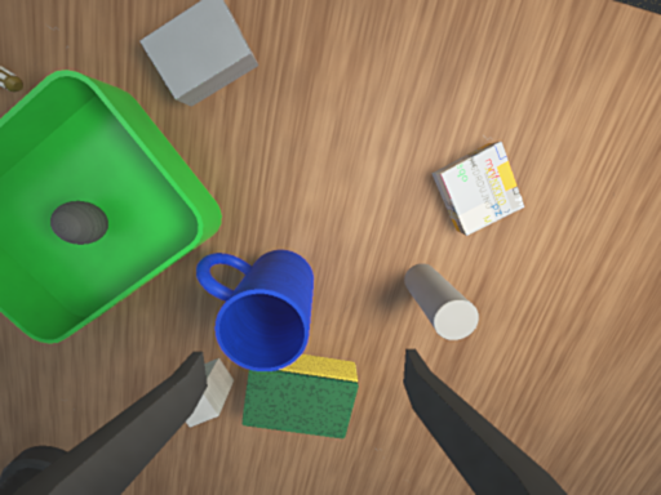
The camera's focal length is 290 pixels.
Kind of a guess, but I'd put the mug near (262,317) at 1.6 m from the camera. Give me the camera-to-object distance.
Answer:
Roughly 0.279 m
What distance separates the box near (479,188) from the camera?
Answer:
Roughly 0.257 m
